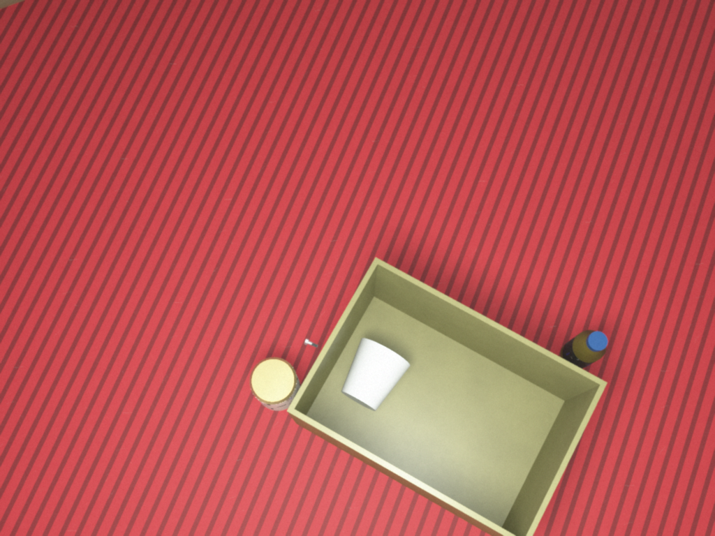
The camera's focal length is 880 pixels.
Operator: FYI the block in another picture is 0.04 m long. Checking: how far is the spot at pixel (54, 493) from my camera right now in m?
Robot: 1.43
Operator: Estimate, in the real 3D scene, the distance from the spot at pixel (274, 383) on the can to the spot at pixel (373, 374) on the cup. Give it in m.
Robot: 0.16
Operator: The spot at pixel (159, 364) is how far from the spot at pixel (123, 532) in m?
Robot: 0.27
